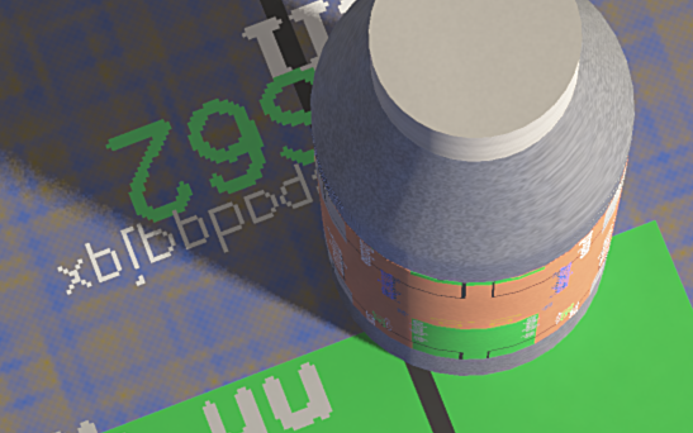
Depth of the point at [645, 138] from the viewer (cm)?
62.6

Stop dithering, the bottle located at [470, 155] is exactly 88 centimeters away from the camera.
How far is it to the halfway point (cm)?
44

